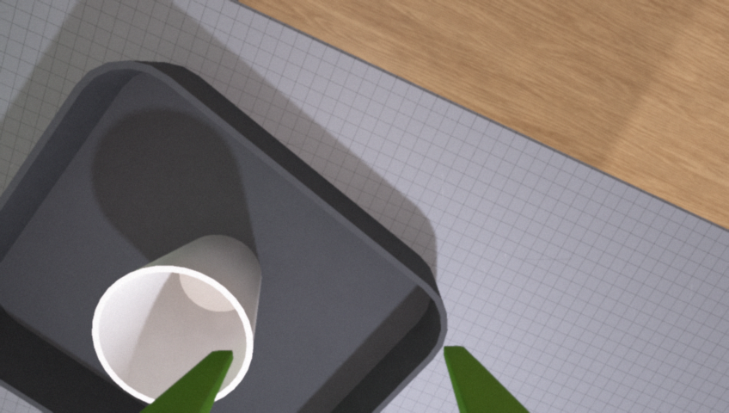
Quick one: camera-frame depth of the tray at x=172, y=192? 323 mm
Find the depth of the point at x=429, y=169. 323 mm
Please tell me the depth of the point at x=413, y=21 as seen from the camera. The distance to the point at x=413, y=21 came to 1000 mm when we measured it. 1000 mm
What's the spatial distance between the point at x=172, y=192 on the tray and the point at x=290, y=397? 181 mm
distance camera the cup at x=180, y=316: 335 mm
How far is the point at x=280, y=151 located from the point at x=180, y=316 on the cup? 135 mm
